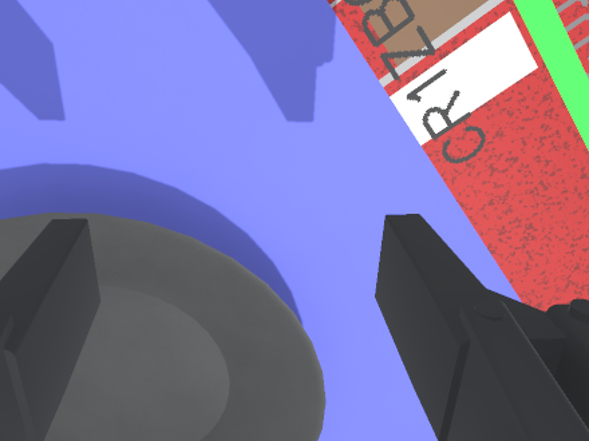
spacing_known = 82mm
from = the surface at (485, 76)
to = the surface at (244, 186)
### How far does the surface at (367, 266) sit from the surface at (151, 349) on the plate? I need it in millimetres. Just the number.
88

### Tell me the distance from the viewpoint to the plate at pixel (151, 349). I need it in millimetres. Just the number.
198

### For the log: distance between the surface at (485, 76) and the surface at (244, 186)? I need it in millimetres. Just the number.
82

